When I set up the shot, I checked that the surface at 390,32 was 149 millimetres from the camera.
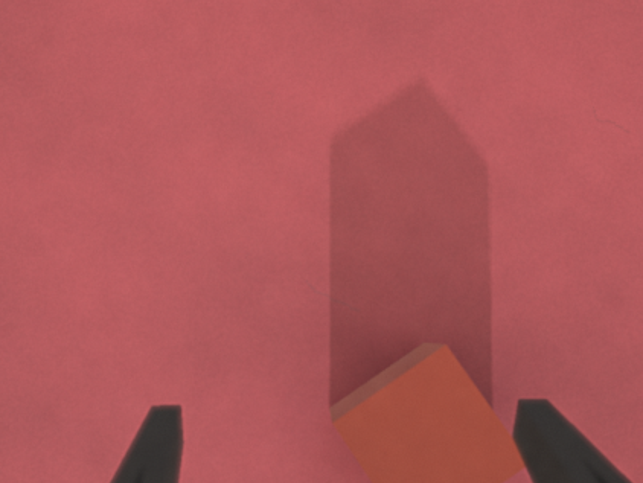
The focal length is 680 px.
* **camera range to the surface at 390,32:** 149 millimetres
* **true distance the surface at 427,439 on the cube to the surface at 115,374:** 65 millimetres
